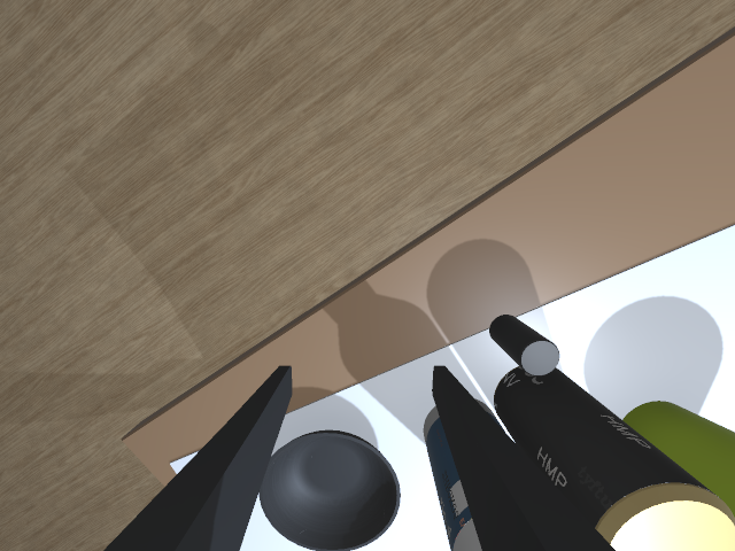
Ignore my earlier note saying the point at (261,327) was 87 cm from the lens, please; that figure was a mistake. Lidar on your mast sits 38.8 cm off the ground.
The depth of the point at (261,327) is 107.4 cm.
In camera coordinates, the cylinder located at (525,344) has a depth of 19 cm.
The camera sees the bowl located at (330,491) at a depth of 27 cm.
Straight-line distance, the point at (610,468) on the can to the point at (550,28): 120.3 cm.
